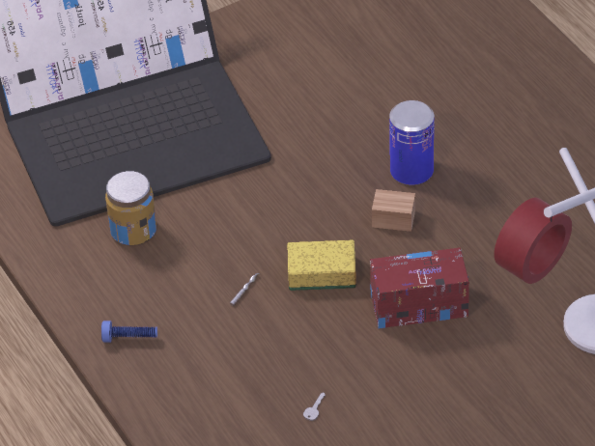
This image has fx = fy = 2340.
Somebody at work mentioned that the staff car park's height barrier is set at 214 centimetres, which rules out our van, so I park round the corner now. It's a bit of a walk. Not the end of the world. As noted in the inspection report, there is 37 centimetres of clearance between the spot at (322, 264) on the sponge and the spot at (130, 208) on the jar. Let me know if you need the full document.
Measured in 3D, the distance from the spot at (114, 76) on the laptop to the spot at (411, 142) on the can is 65 centimetres.
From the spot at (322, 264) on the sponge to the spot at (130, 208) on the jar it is 37 centimetres.
